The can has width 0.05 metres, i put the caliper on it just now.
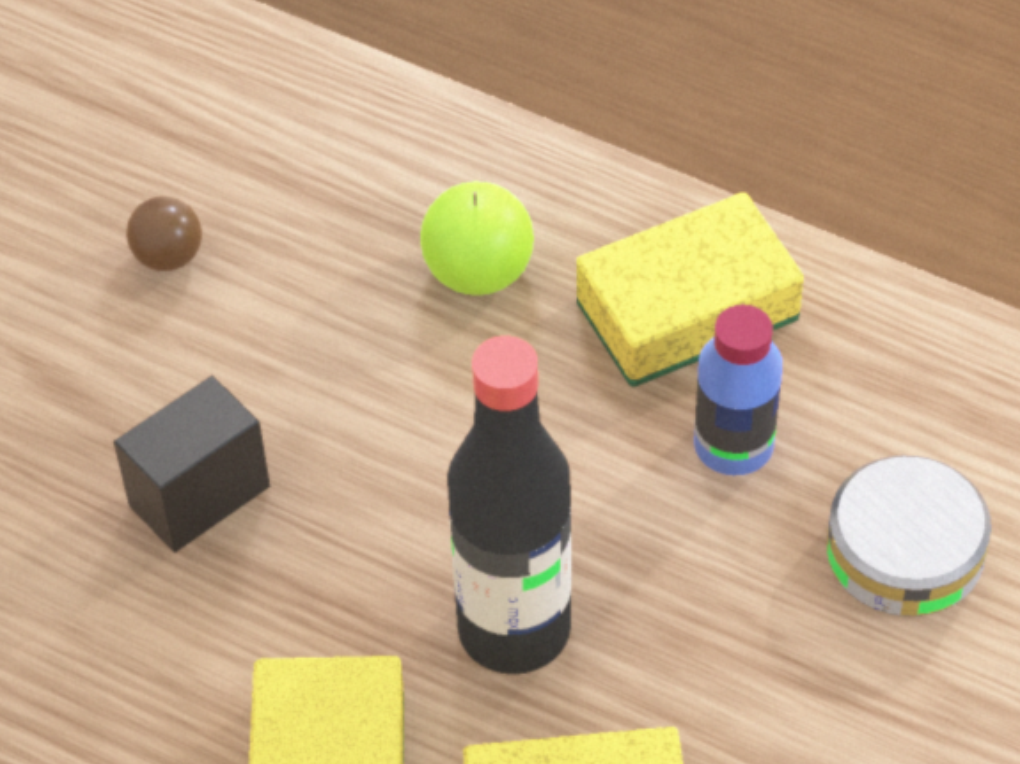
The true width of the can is 0.05 metres.
